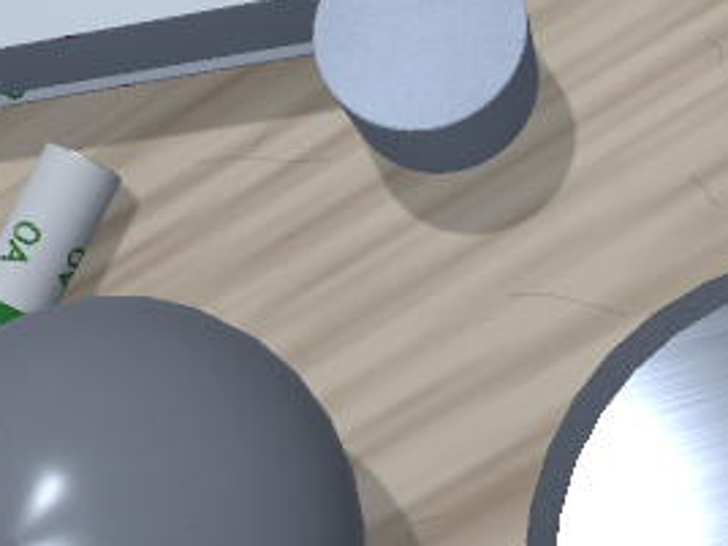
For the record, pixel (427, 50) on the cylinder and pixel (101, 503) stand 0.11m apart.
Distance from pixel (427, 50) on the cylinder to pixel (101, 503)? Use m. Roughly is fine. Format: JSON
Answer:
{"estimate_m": 0.11}
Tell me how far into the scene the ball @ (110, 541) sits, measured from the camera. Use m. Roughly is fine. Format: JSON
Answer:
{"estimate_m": 0.19}
